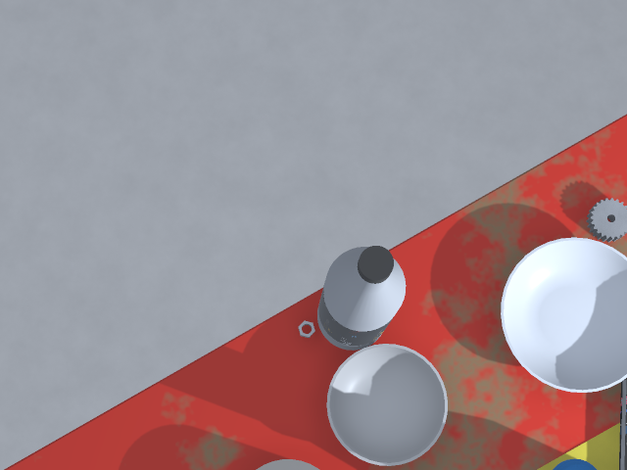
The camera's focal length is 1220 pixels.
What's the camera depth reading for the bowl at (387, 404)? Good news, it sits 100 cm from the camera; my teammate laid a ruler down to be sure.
100 cm.

